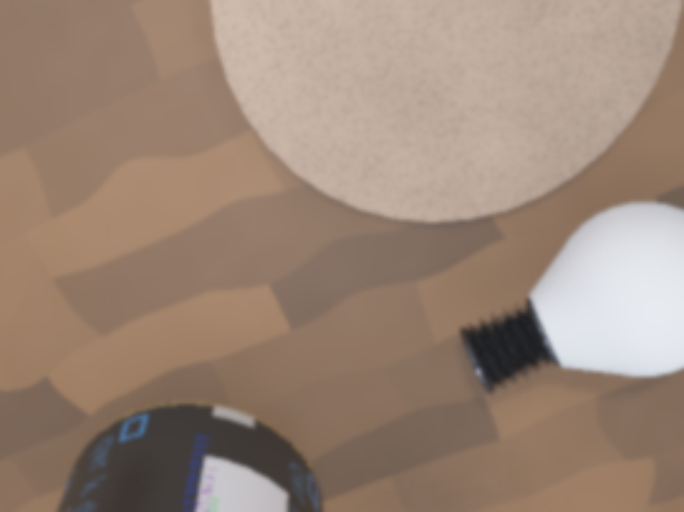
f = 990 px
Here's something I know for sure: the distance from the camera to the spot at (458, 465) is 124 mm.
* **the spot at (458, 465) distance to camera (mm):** 124
